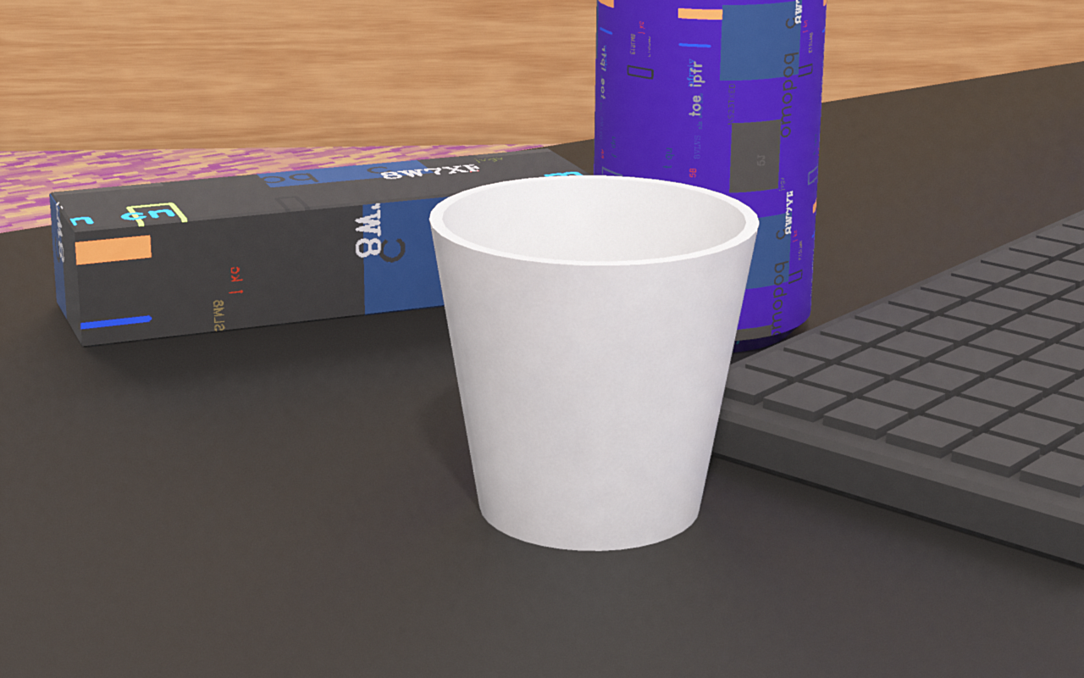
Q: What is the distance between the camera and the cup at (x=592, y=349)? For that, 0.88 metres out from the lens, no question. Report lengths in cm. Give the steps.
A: Depth ~ 88.0 cm (your figure)
No estimate is needed, so the answer is 88.0 cm.
